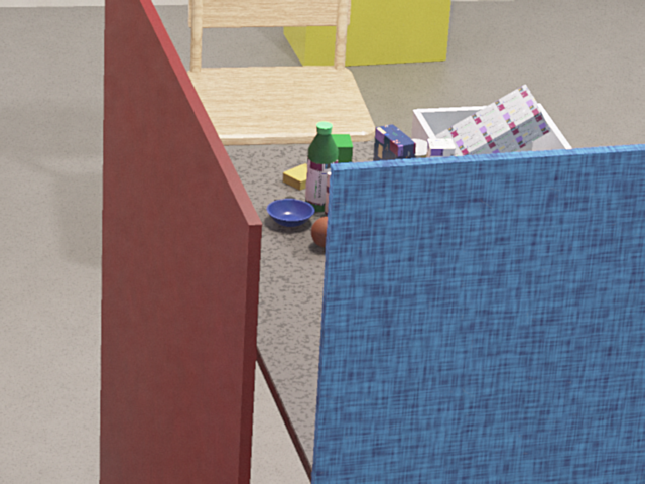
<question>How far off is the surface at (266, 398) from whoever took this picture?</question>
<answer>About 5.72 m.</answer>
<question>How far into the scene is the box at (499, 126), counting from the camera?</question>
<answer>About 4.52 m.</answer>
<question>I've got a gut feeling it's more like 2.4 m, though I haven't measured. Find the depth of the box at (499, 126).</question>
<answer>About 4.52 m.</answer>
